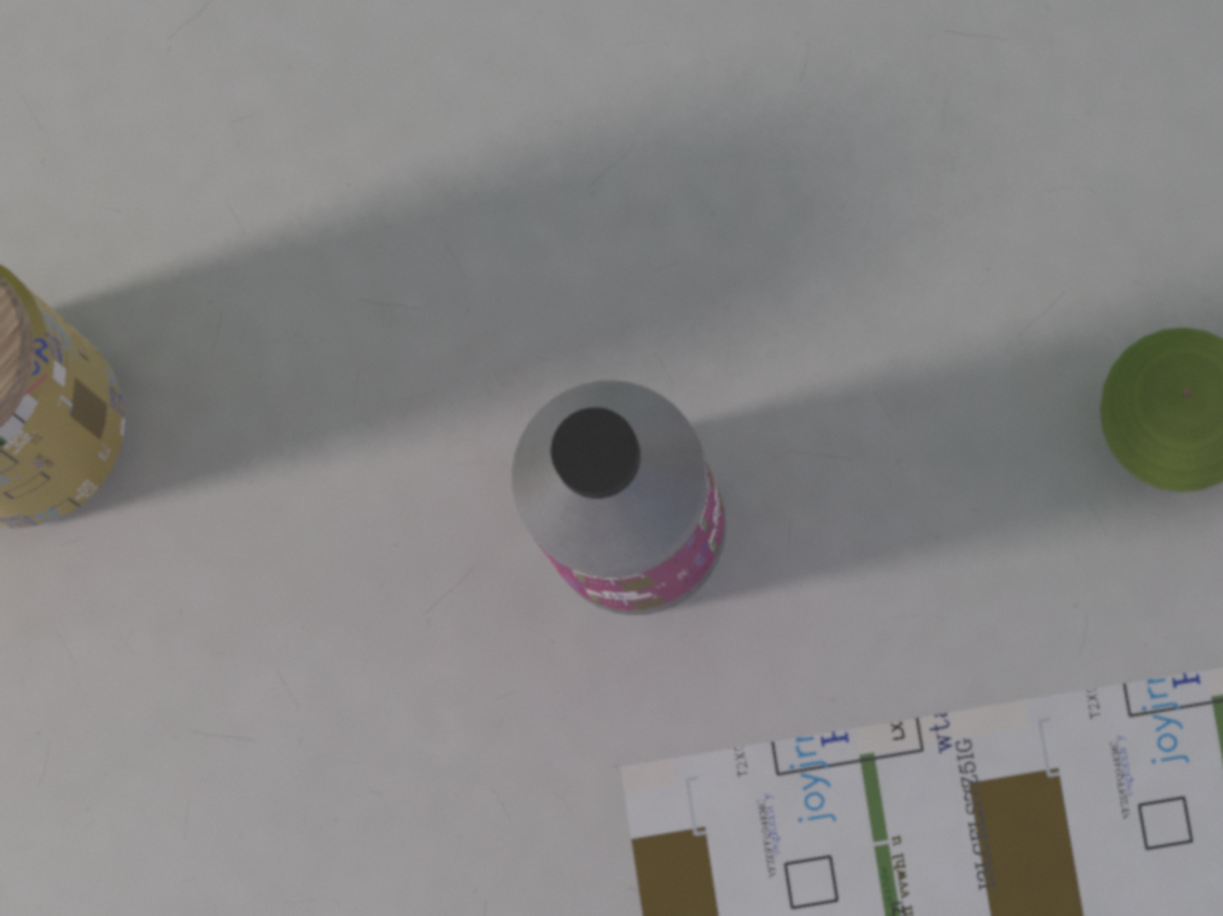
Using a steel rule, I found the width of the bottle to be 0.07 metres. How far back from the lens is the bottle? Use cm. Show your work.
Actual size: about 7.0 cm (given)
Edge pixels: (541, 546), (700, 450)
Size in the image = sqrt((700 - 541)^2 + (546 - 450)^2) = 186 px
Focal length: about 3880 px
Distance = focal length * actual size / size in the image = 3880 * 7.0 / 186 = 146.0 cm
